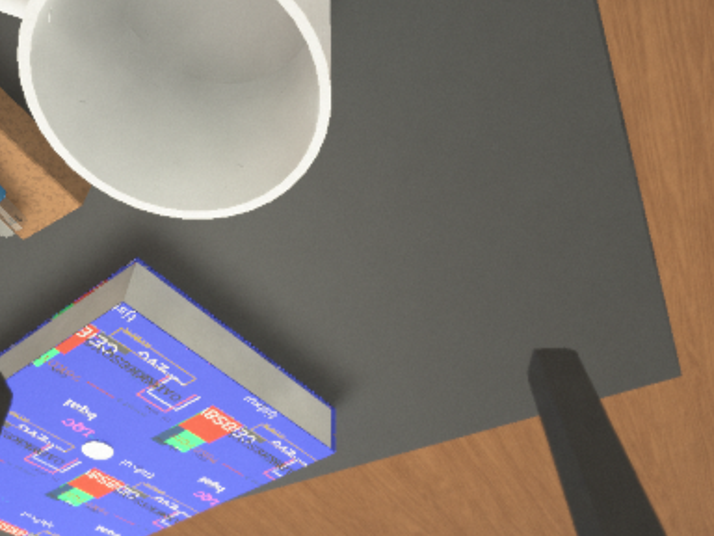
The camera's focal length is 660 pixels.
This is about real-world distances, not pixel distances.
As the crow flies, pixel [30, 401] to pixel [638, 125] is 1.085 m.
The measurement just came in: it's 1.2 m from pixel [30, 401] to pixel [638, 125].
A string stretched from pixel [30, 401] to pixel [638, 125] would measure 1.2 m.
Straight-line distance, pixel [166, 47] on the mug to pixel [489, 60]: 0.145 m.
